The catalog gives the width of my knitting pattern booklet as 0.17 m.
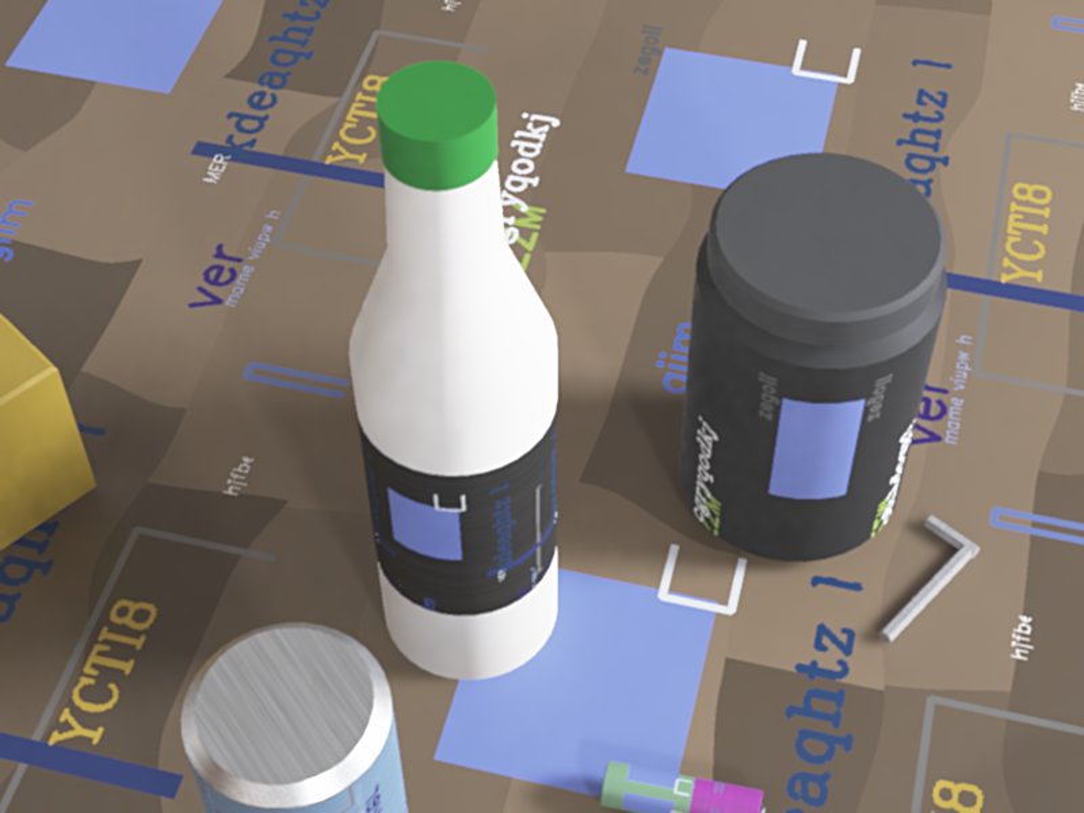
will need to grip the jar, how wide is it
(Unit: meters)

0.078 m

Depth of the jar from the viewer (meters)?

0.554 m

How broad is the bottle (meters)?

0.058 m

